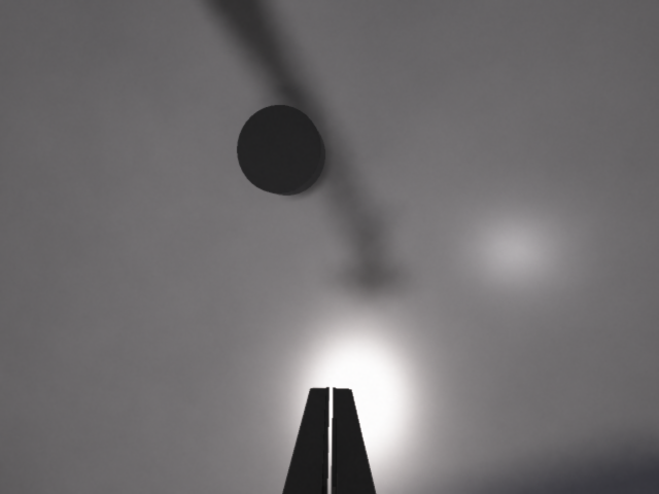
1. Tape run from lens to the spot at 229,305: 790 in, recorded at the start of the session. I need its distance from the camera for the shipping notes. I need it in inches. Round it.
It looks closer to 10 in, so I'd double-check that 790 in.
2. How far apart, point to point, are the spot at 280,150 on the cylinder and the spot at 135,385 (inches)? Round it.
about 9 in
